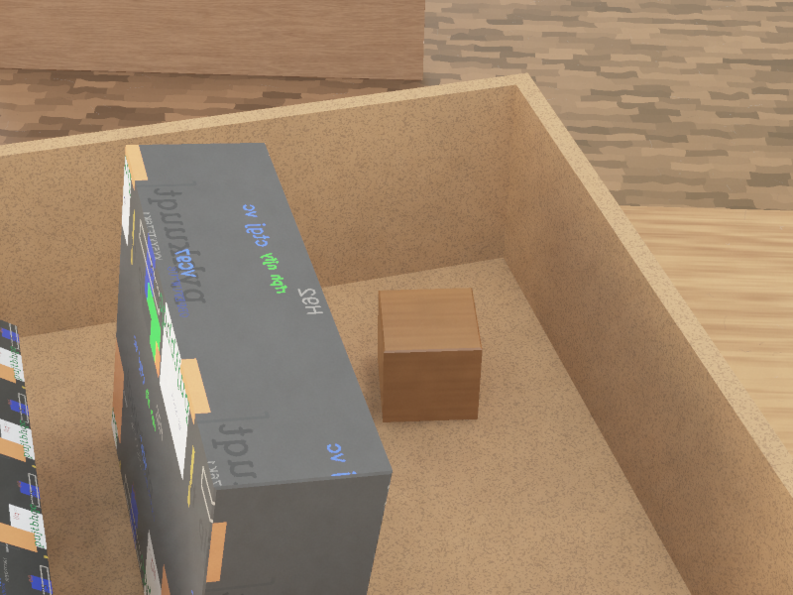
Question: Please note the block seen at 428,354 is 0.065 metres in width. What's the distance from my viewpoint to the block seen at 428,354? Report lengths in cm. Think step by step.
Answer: Real span ≈ 6.5 cm (as stated)
Edges: (377, 356), (480, 353)
Span in pixels = √((480 - 377)² + (356 - 353)²) = 103 px
Focal length ≈ 1460 px
Depth = focal length · real span / span in pixels = 1460 · 6.5 / 103 = 92.1 cm
